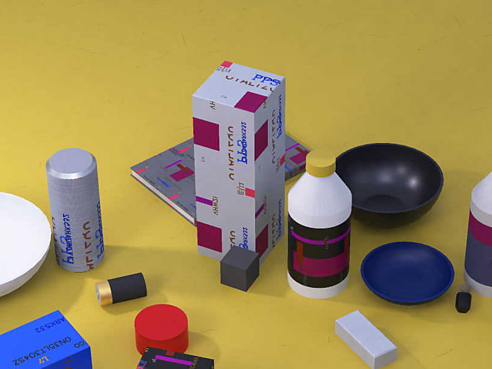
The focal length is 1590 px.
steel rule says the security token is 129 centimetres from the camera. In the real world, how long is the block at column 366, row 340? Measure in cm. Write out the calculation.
Distance from the camera ≈ 160.7 cm
Edge pixels: (342, 317), (389, 363)
Apparent size = sqrt((389 - 342)^2 + (363 - 317)^2) = 66 px
Real size = distance from the camera * apparent size / focal length = 160.7 * 66 / 1590 = 6.7 cm
